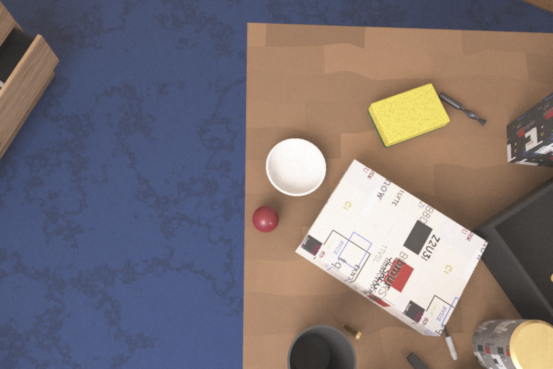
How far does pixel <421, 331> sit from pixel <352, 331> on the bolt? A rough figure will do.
Roughly 10 centimeters in a straight line.
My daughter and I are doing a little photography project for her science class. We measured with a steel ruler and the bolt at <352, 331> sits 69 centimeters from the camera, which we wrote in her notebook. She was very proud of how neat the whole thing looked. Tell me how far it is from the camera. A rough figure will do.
69 centimeters from the camera.
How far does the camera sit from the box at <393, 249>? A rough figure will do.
That's 67 centimeters.
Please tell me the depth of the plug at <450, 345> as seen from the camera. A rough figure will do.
Depth: 69 centimeters.
